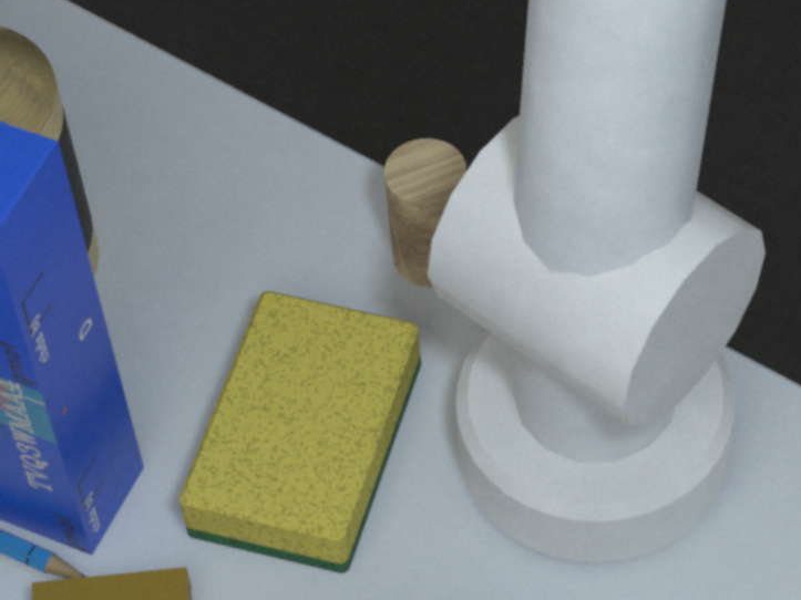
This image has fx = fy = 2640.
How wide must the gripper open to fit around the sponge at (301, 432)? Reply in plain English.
In reality, the sponge at (301, 432) is 6 centimeters wide.
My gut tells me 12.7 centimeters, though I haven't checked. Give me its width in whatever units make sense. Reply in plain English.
The width of the sponge at (301, 432) is 6 centimeters.
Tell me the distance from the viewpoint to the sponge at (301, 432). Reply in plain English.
The sponge at (301, 432) has a depth from the camera of 87.2 centimeters.
